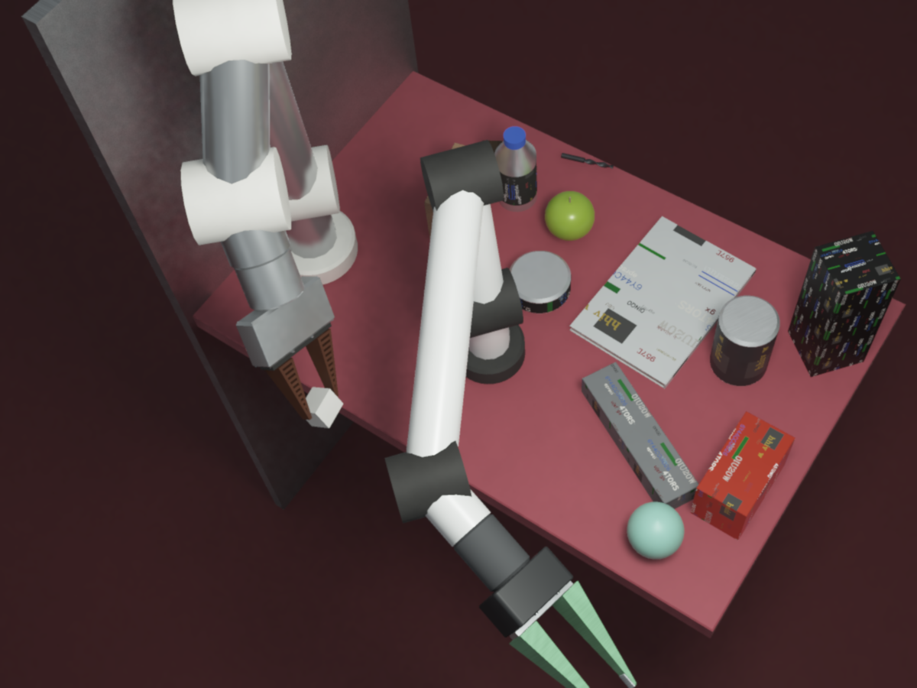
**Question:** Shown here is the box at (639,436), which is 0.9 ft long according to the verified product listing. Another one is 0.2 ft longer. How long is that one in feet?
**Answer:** 1.1 ft

